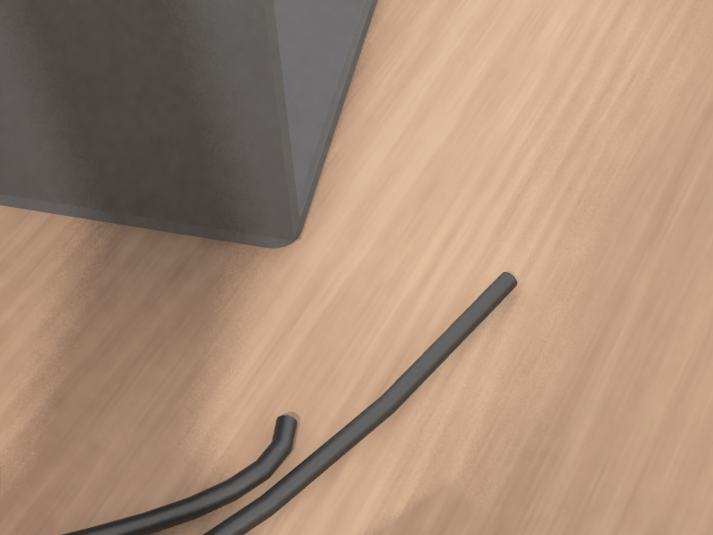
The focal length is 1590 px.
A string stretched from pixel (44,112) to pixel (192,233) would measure 70 millimeters.
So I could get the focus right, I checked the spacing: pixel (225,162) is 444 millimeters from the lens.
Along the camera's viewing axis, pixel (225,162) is 444 millimeters out.
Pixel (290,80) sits 520 millimeters from the camera.
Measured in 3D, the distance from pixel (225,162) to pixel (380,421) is 84 millimeters.
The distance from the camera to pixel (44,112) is 441 millimeters.
